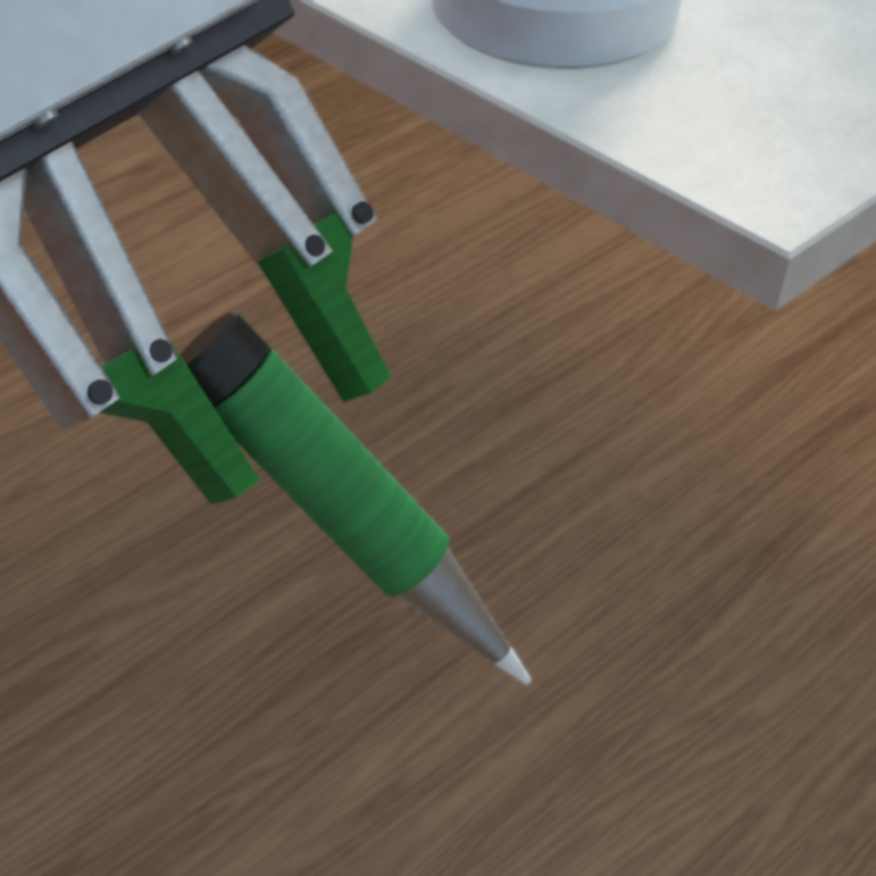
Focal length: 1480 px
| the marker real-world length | 10.6 centimeters |
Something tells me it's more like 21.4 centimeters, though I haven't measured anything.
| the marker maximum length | 10.6 centimeters |
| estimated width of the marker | 1.8 centimeters |
